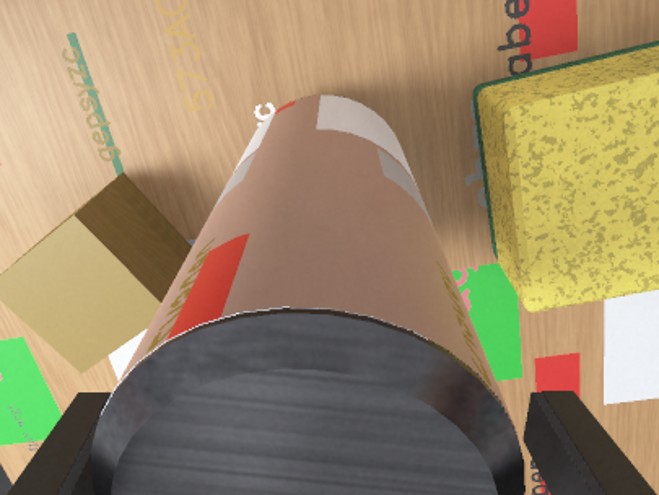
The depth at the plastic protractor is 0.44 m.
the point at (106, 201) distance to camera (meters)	0.17
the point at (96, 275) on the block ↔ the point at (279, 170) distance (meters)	0.08
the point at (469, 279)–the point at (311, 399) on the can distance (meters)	0.16
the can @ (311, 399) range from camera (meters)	0.06
